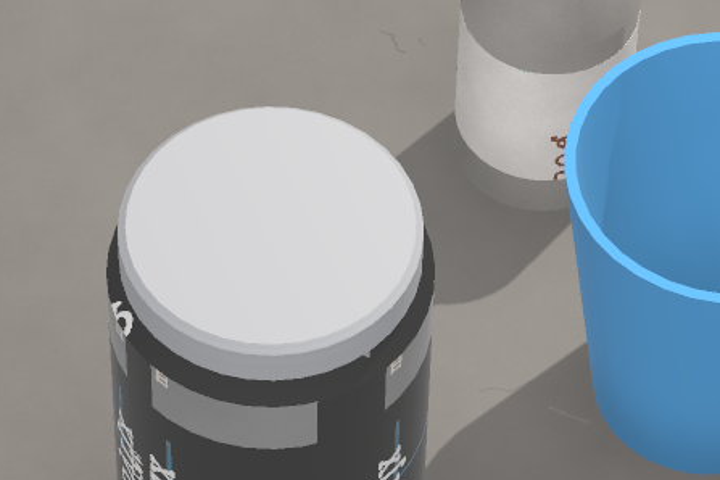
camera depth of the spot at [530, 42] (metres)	1.255
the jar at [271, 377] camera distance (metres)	1.121
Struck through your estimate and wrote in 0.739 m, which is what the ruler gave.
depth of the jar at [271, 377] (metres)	0.739
